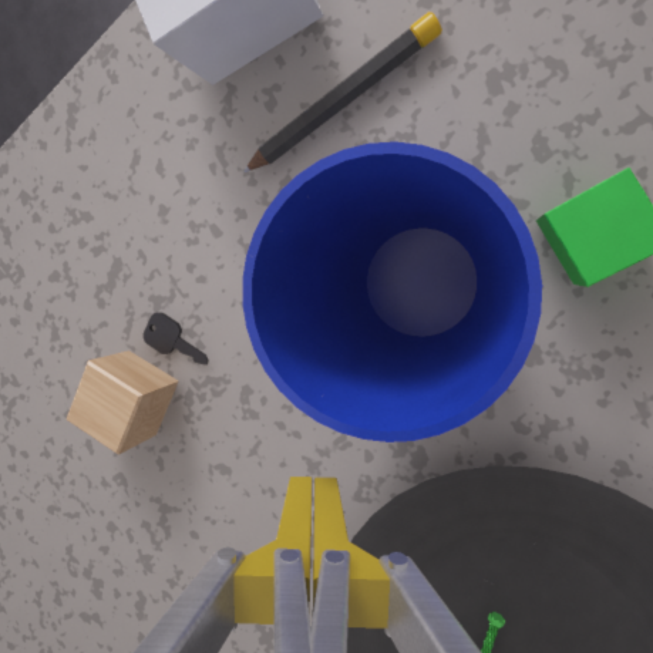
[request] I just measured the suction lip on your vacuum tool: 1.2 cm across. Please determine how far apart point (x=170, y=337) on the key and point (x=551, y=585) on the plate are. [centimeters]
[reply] 22.2 cm
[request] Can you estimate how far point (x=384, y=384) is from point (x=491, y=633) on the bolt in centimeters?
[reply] 15.1 cm
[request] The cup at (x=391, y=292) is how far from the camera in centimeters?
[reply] 25.1 cm
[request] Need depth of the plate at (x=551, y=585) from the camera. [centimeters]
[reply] 24.7 cm
